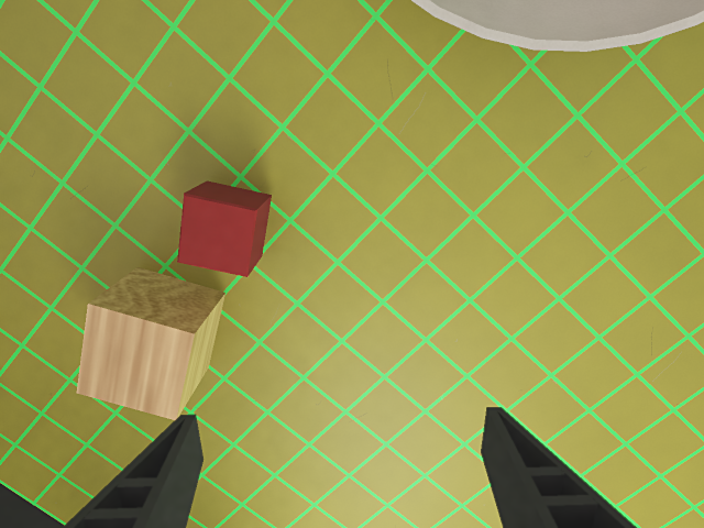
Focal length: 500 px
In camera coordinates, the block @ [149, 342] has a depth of 8.5 in.
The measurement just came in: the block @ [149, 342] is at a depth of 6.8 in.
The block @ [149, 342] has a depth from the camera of 6.8 in.
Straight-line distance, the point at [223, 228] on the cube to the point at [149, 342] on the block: 1.9 in.
